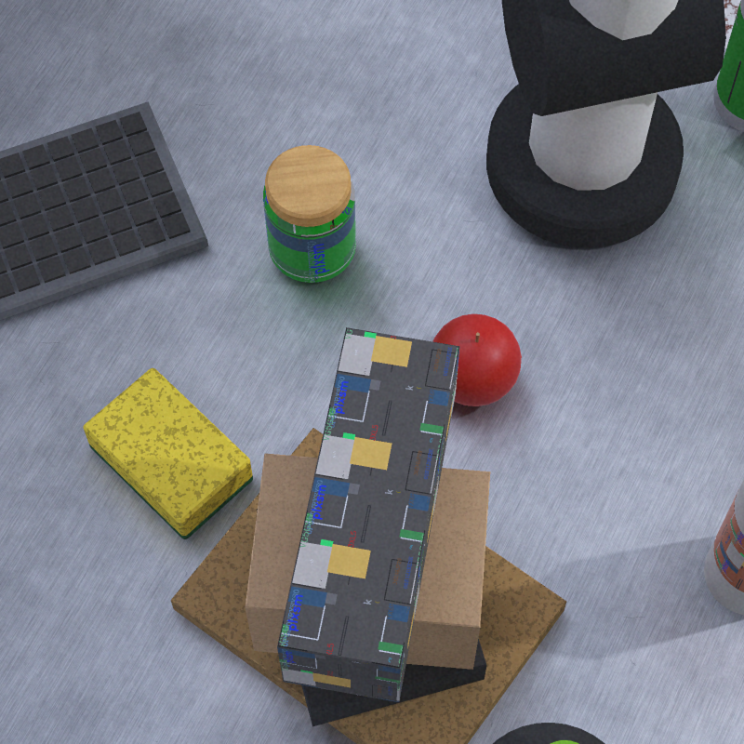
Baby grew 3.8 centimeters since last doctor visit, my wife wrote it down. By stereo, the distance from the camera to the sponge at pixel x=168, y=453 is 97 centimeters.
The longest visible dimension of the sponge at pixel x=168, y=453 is 8.4 centimeters.
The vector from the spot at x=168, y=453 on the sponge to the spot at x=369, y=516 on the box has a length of 20.1 centimeters.
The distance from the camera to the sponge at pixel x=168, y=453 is 97 centimeters.
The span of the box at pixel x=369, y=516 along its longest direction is 16.5 centimeters.
